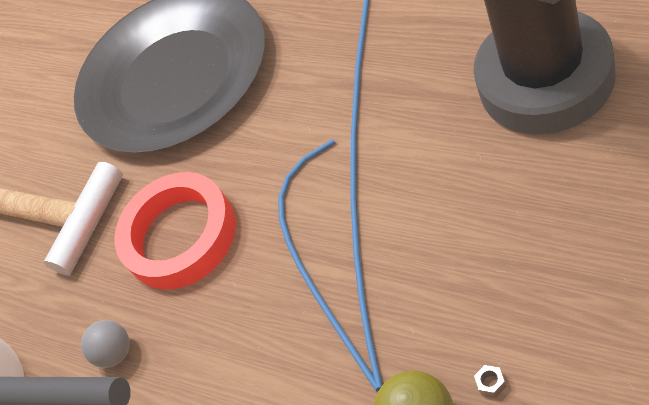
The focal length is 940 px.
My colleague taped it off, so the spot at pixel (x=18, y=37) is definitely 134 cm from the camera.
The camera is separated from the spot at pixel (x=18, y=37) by 134 cm.
